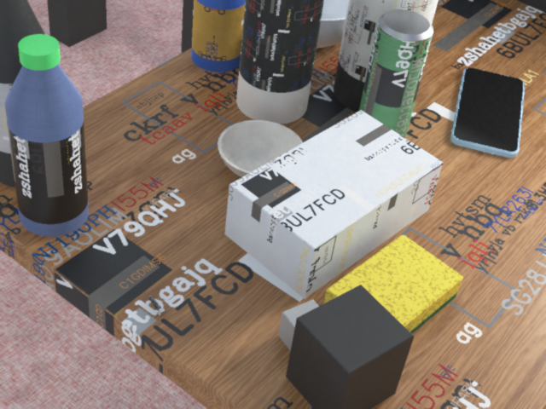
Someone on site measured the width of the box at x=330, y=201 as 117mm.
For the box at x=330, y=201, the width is 117mm.
